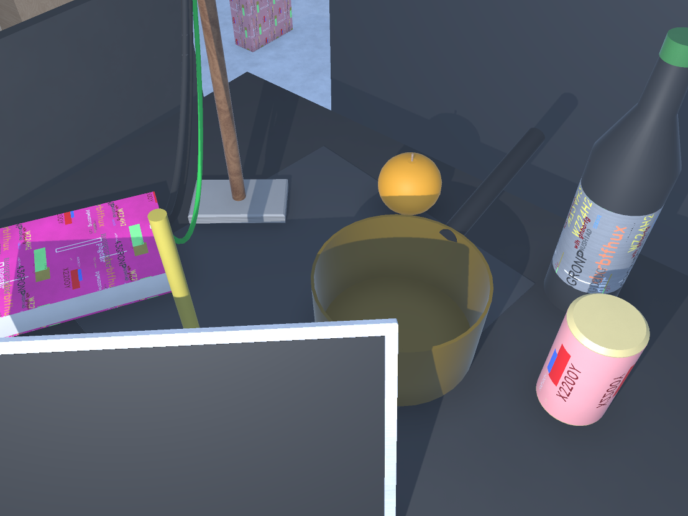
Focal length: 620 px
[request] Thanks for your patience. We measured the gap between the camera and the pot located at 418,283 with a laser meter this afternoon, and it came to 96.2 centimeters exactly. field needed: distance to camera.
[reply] 96.2 centimeters.
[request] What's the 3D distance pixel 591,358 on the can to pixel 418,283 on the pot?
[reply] ~31.6 centimeters.
